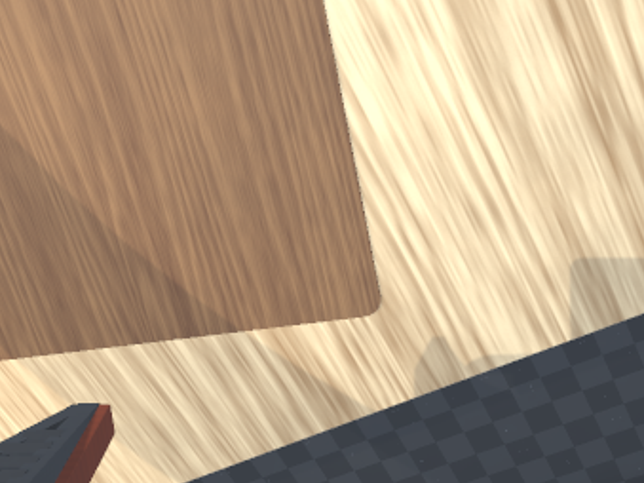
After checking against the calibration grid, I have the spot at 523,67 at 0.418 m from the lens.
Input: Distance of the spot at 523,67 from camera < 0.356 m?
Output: No.
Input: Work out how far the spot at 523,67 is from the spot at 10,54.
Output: Approximately 0.283 m.
